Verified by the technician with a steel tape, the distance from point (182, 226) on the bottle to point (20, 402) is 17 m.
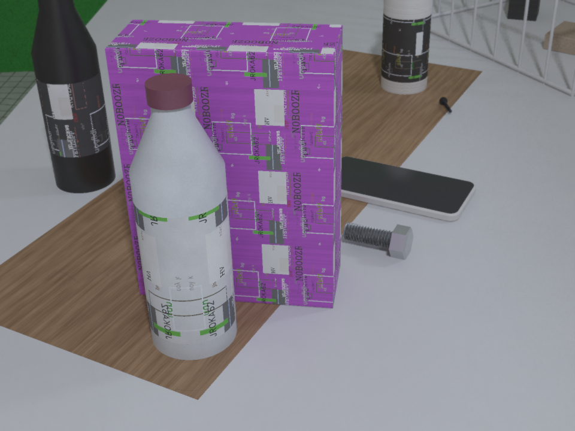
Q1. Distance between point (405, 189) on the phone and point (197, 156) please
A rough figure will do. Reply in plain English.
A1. Approximately 31 cm.

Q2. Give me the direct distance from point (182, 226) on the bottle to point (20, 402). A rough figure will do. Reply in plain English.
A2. It looks closer to 17 cm, so I'd double-check that 17 m.

